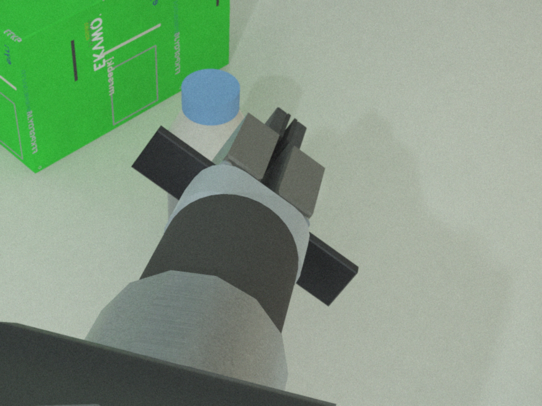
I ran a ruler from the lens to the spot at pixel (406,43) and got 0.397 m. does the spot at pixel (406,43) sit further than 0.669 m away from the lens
no
